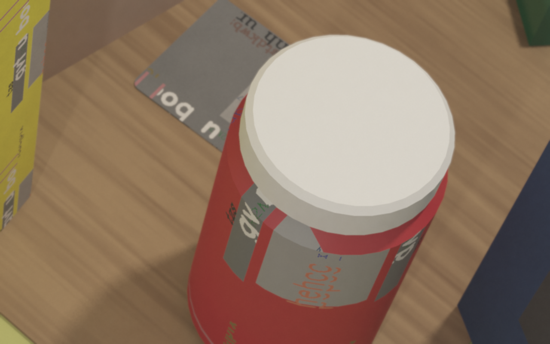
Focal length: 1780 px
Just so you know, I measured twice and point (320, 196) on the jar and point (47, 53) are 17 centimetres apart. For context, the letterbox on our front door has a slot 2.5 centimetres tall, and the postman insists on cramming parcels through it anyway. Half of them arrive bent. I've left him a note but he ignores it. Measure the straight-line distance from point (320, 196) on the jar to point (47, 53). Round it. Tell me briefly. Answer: According to the information above, 17 centimetres.
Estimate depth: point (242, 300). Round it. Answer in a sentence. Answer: It's 56 centimetres away.
